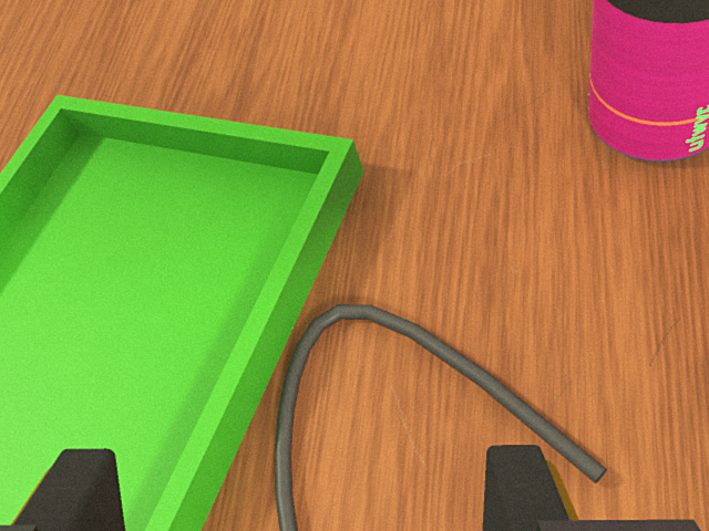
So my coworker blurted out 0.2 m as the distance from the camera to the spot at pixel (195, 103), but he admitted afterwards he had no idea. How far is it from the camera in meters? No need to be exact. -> around 0.37 m
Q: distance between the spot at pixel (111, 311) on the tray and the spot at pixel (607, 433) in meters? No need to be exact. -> around 0.2 m
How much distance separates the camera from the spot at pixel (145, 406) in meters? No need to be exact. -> around 0.28 m
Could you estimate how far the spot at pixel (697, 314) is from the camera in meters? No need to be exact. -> around 0.26 m
